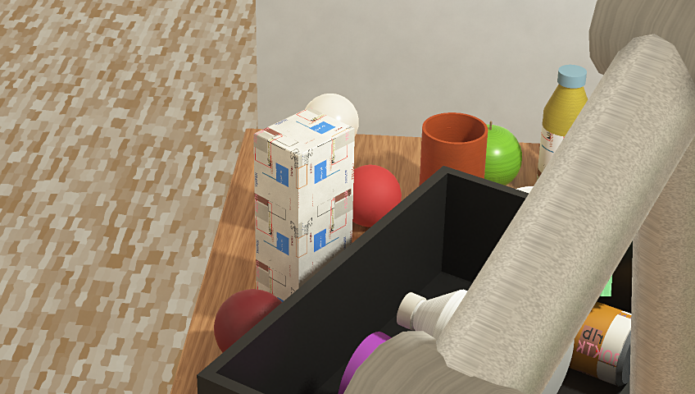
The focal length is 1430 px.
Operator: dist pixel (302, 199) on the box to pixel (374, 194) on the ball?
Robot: It comes to 0.7 feet.
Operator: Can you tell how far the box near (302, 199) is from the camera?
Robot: Its depth is about 4.3 feet.
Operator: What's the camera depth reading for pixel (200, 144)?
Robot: I'd estimate 11.1 feet.
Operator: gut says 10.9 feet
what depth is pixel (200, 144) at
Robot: Roughly 11.1 feet.
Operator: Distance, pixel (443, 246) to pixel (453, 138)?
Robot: Around 0.5 feet, point to point.
